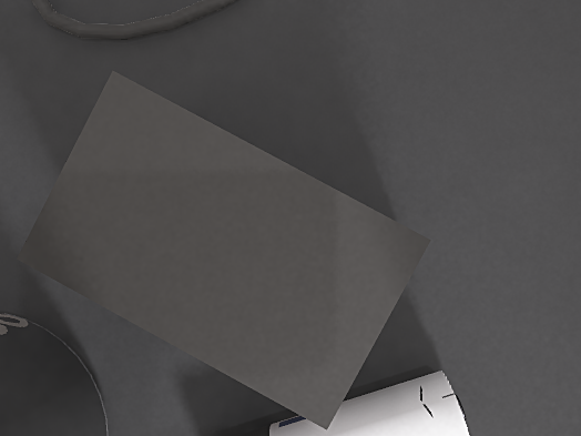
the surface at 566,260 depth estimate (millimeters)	151
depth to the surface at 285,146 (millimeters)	157
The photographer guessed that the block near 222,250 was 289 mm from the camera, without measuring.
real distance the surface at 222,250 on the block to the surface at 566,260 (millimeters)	100
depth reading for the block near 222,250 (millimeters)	115
